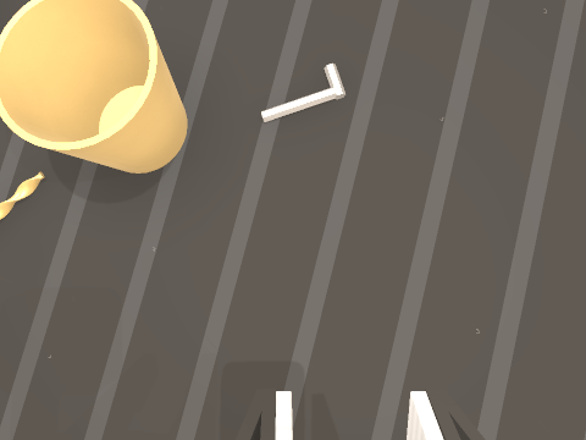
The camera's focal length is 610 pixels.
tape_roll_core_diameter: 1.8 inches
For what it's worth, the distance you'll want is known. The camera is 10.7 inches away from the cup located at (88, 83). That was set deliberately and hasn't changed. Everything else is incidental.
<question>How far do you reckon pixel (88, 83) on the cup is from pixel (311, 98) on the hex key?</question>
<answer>4 inches</answer>
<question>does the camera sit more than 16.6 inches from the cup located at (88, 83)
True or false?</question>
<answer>False</answer>
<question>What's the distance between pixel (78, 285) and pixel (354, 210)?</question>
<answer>5.1 inches</answer>
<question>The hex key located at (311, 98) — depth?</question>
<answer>10.9 inches</answer>
